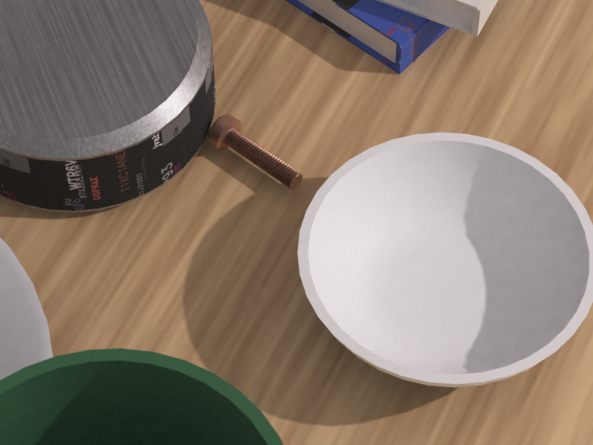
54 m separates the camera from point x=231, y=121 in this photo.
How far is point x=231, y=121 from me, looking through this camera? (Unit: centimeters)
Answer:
That 54 m doesn't fit this picture. I'd estimate 54 centimeters.
